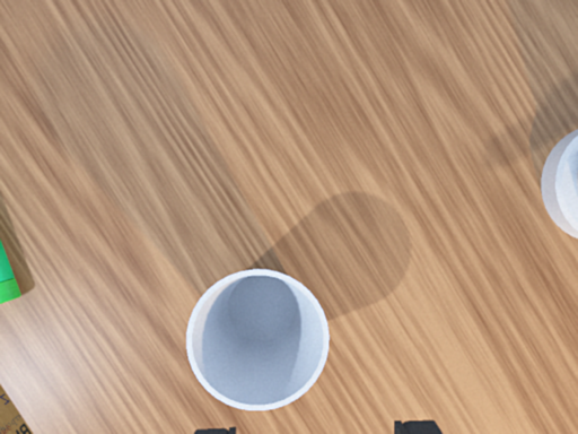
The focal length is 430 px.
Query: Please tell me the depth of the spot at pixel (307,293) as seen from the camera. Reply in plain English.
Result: It's 246 millimeters away.
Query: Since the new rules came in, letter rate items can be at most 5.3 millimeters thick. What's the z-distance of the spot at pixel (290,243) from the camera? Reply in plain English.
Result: Somewhere near 327 millimeters.
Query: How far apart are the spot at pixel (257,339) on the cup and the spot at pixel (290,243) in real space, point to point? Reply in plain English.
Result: That's roughly 76 millimeters.
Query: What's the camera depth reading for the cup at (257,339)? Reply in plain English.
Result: Estimated at 325 millimeters.
